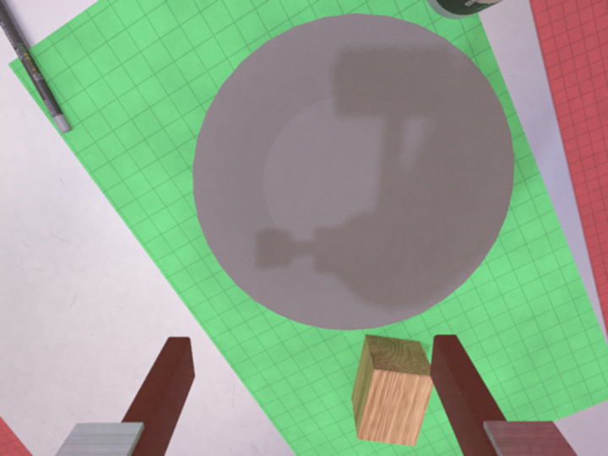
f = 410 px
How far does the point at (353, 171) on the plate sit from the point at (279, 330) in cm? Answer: Going straight from the point at (353, 171) on the plate to the point at (279, 330) covers 15 centimetres.
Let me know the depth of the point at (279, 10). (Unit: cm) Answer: The camera sees the point at (279, 10) at a depth of 27.1 centimetres.
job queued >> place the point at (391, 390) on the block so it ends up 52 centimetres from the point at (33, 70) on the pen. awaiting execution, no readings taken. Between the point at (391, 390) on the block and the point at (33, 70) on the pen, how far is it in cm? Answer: The direct distance between the point at (33, 70) on the pen and the point at (391, 390) on the block works out to 34.3 centimetres.
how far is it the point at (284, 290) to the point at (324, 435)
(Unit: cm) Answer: In the real scene, the point at (284, 290) and the point at (324, 435) are separated by 16.6 centimetres, point to point.
